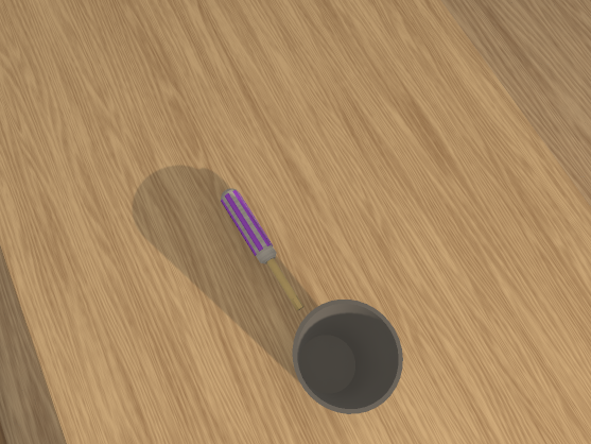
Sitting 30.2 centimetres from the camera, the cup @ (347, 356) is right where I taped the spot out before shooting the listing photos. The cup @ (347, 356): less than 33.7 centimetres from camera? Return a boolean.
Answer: True
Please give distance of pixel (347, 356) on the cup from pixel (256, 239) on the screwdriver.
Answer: 8.8 centimetres.
